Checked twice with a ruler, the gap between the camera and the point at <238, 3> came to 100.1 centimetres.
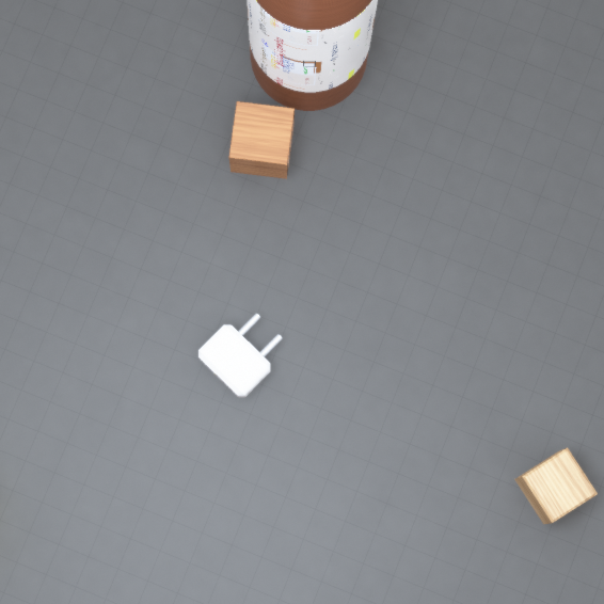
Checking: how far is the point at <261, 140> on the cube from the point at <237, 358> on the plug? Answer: 13.6 centimetres.
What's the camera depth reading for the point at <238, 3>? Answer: 100.1 centimetres.
